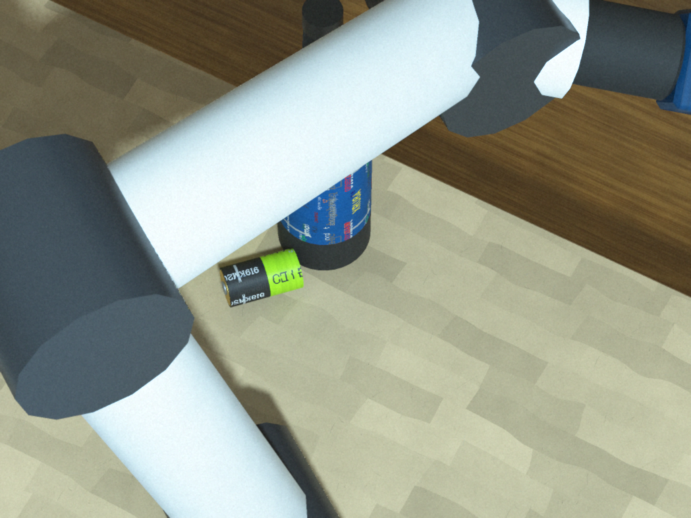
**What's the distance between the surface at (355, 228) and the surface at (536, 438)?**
0.22 metres

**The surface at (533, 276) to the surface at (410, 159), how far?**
0.65 metres

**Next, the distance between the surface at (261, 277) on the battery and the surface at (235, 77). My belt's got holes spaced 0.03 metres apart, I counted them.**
0.76 metres

